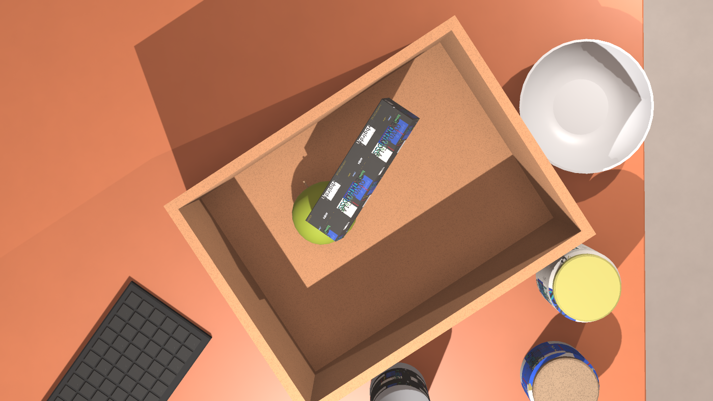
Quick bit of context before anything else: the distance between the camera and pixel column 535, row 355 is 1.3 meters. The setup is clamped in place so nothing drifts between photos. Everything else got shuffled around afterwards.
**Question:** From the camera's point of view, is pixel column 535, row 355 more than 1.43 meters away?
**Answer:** Nope

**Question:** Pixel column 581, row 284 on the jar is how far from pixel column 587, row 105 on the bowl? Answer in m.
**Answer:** Around 0.2 meters

